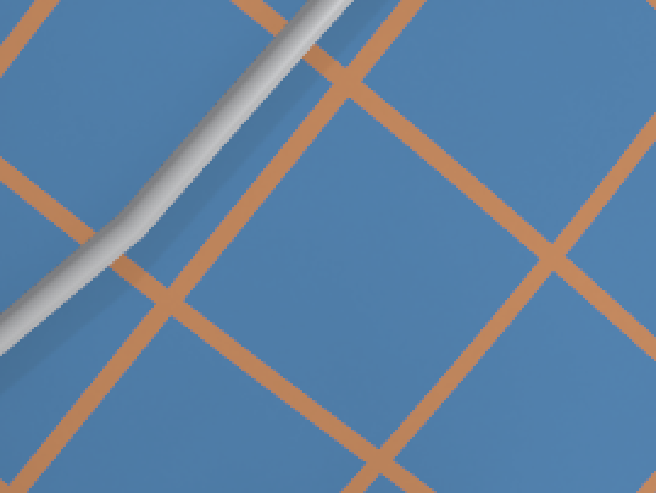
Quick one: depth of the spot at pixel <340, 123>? Roughly 11.4cm.
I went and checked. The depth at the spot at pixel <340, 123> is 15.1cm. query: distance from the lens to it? 15.1cm.
